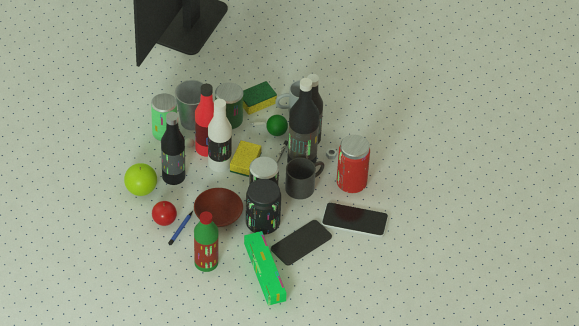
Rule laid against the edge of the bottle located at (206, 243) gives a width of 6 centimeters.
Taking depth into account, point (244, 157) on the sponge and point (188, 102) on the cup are 24 centimeters apart.
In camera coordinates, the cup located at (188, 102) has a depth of 510 centimeters.
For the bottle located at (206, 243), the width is 6 centimeters.
